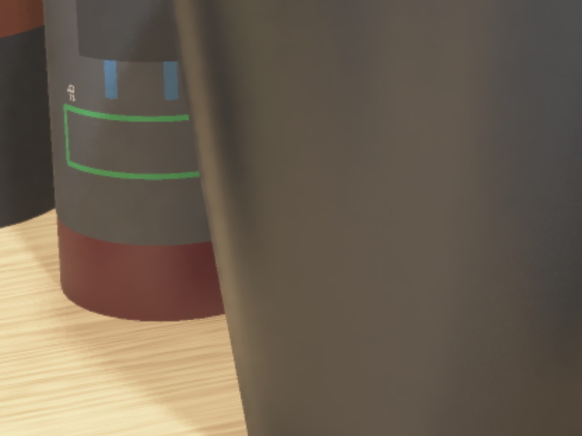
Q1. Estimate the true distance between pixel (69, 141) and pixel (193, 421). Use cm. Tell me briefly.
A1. Somewhere around 6.4 cm.

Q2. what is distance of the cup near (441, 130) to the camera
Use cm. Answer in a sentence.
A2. I'd estimate 29.3 cm.

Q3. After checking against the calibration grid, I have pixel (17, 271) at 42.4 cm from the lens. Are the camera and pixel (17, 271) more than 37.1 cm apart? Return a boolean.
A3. True

